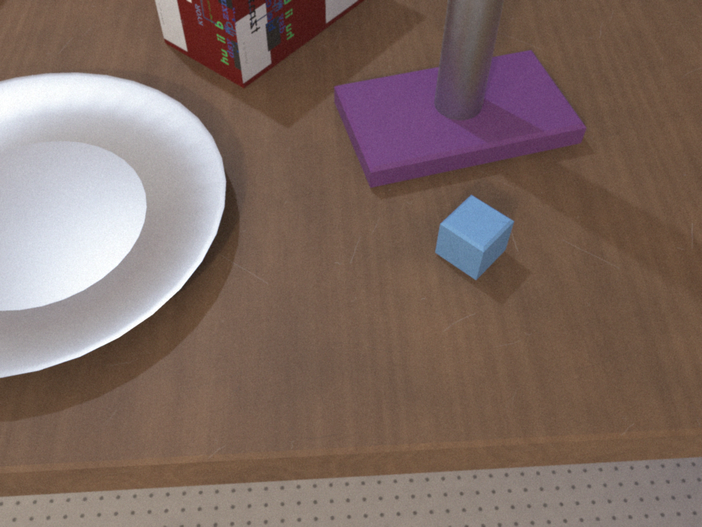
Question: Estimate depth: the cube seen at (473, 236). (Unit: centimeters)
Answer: 31.4 cm

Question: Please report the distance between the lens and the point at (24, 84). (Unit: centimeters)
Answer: 38.5 cm

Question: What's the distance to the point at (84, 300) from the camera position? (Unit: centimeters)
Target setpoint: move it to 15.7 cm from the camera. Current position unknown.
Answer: 31.2 cm

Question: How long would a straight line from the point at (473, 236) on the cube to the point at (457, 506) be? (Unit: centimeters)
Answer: 65.6 cm

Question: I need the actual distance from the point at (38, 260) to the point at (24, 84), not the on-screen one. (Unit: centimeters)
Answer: 11.6 cm

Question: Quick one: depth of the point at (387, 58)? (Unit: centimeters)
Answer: 42.6 cm

